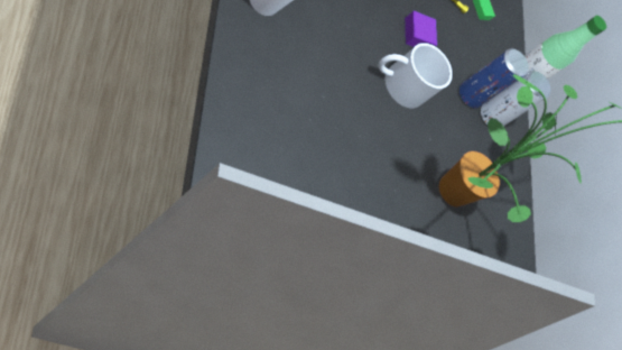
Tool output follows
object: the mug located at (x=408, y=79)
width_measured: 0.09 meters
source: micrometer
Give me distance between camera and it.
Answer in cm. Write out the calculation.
True size = 9.0 cm, as given
Edge pixels: (388, 88), (446, 59)
Apparent size = sqrt((446 - 388)^2 + (88 - 59)^2) = 65 px
Focal length ≈ 1050 px
Distance from the camera = focal length * true size / apparent size = 1050 * 9.0 / 65 = 145.4 cm
